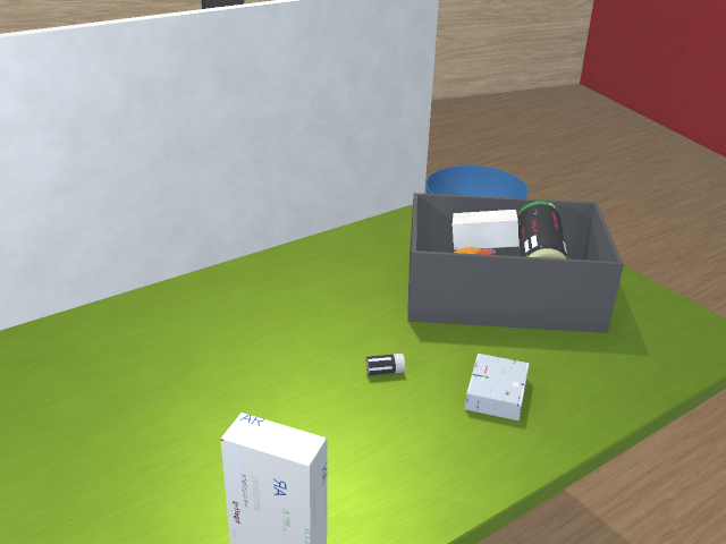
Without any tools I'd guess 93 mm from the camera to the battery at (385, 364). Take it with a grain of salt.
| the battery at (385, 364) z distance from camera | 1053 mm |
